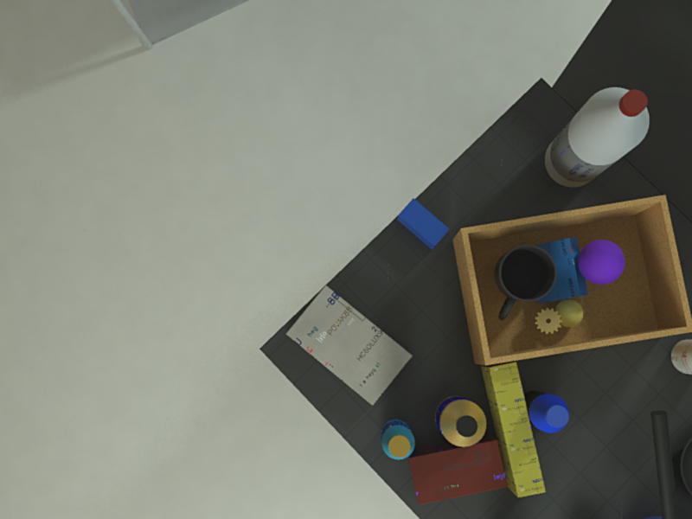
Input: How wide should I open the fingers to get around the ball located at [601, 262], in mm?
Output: ~63 mm.
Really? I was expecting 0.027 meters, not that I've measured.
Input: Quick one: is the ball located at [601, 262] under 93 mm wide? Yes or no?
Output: Yes.
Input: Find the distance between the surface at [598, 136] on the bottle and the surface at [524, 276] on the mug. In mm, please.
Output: ~269 mm.
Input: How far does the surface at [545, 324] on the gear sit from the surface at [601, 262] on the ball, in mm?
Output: ~130 mm.
